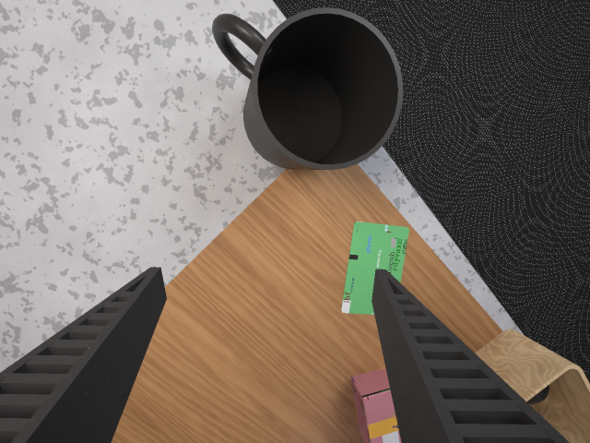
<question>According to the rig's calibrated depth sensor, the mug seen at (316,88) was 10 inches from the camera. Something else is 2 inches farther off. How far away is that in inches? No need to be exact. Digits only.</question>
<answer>12</answer>
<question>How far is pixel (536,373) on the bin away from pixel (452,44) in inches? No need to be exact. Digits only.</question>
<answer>40</answer>
